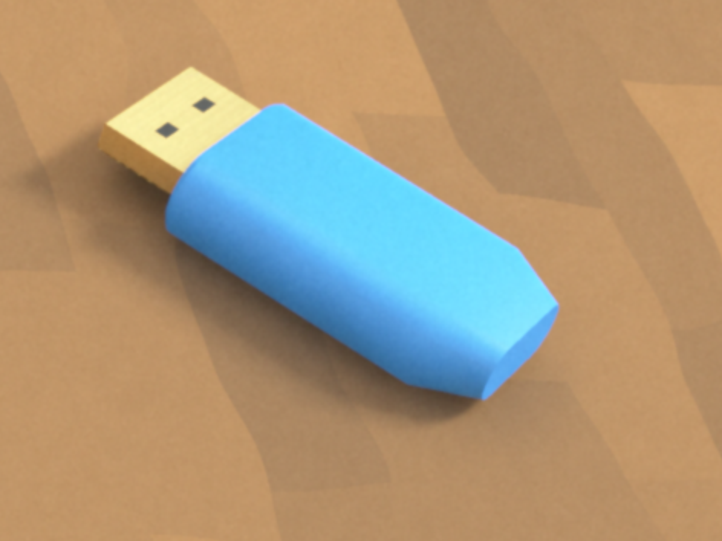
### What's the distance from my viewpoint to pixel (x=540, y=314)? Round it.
27 cm

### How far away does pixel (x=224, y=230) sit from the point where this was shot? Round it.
26 cm

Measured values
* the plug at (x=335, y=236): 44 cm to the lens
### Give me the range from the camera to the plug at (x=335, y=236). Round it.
44 cm

